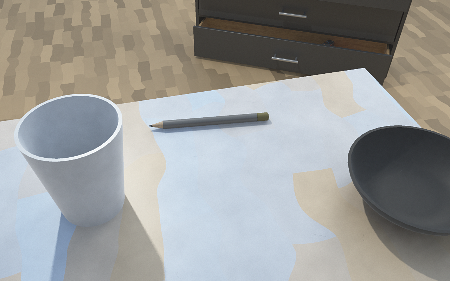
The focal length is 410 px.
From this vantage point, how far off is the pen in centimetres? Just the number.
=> 47.9
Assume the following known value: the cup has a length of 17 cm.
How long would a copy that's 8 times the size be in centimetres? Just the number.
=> 136
